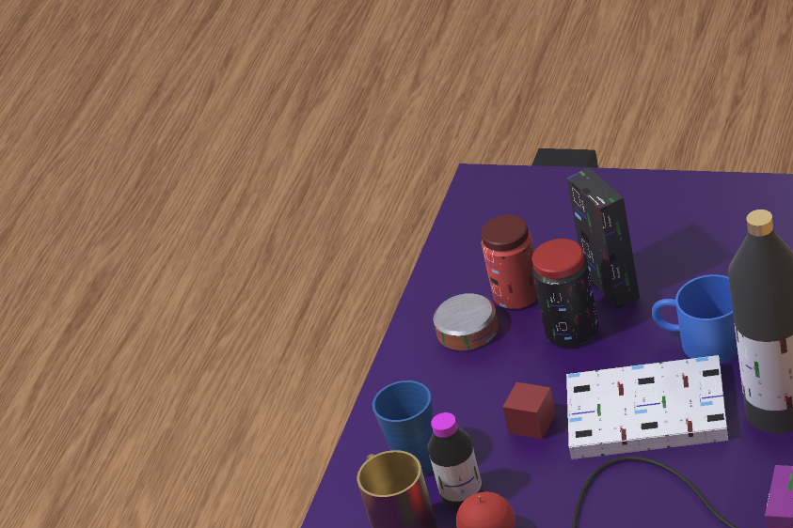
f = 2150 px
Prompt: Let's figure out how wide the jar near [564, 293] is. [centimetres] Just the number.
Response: 7

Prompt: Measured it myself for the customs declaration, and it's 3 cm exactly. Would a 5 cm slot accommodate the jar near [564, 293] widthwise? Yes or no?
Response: yes

